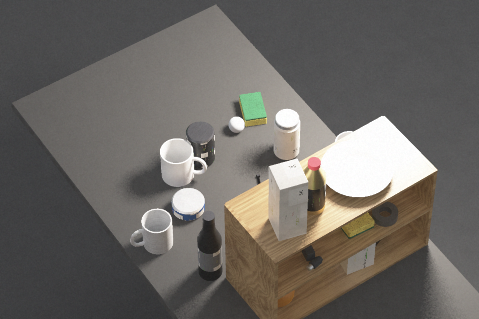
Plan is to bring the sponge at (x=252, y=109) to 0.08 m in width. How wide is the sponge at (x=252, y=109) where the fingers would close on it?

I'd say 0.06 m.

